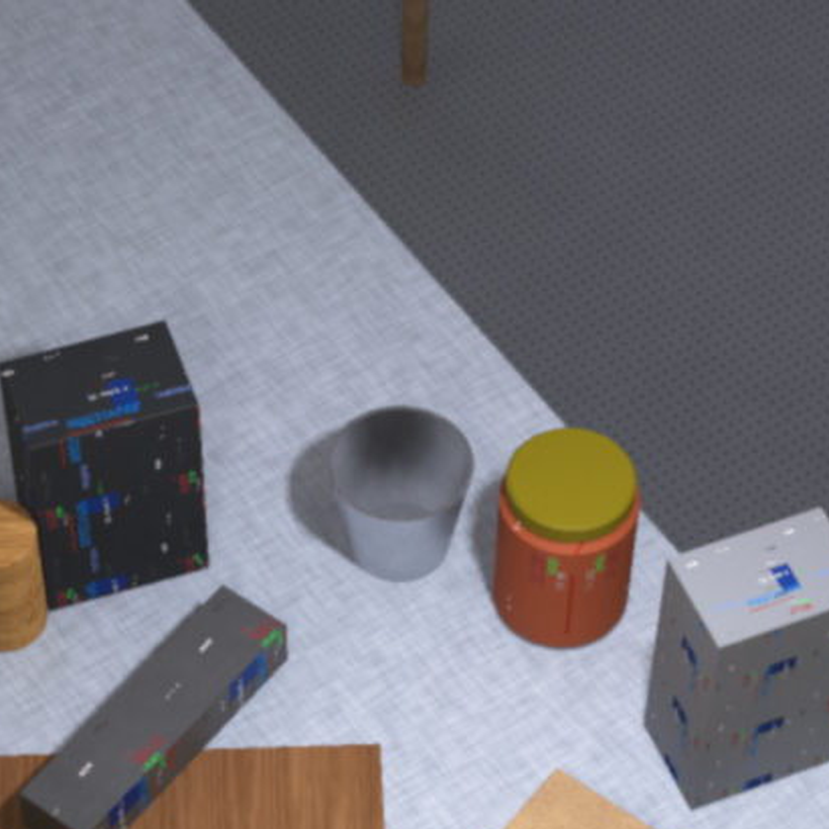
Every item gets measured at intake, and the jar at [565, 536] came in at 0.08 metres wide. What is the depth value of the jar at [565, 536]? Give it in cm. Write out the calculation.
True size ≈ 8.0 cm (from the question)
Opposite edges: (497, 529), (634, 545)
Size in the image = √((634 - 497)² + (545 - 529)²) = 138 px
Focal length ≈ 3110 px
Depth = focal length × true size / size in the image = 3110 × 8.0 / 138 = 180.3 cm
